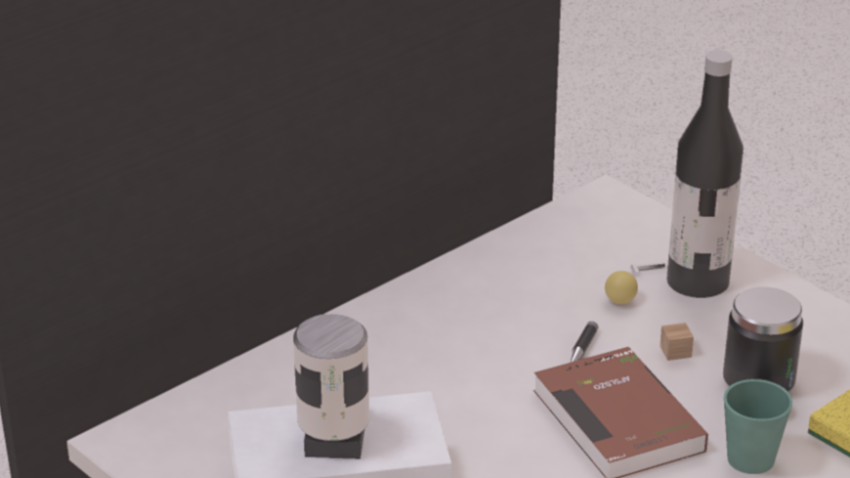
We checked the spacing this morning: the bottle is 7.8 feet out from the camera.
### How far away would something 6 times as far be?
46.8 feet

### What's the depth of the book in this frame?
7.4 feet

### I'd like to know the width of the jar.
0.3 feet

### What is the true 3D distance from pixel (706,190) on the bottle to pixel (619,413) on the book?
1 foot

